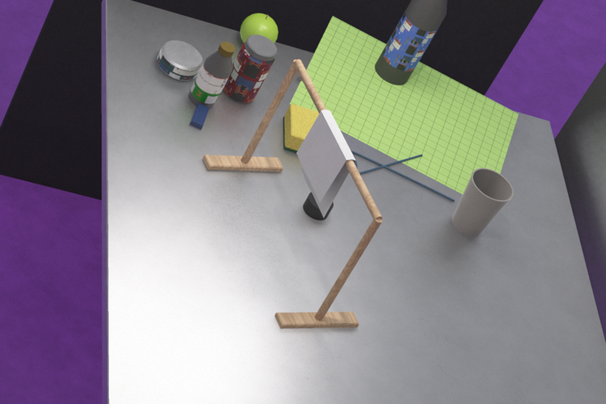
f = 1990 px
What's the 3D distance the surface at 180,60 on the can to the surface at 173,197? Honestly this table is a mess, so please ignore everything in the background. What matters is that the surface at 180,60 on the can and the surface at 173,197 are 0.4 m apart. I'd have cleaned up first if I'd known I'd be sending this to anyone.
0.4 m

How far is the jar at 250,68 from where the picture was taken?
About 4.2 m

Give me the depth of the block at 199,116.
About 4.2 m

